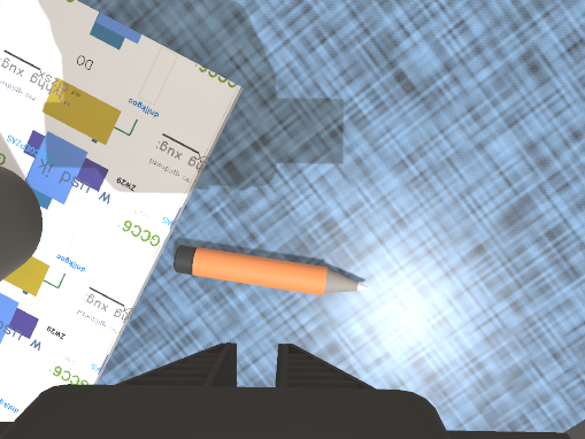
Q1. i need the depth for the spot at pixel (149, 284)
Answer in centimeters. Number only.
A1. 28.2

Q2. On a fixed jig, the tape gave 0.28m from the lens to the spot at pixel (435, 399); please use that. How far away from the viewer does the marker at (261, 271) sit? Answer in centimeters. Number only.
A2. 26.1

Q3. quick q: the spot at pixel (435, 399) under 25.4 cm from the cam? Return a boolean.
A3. false

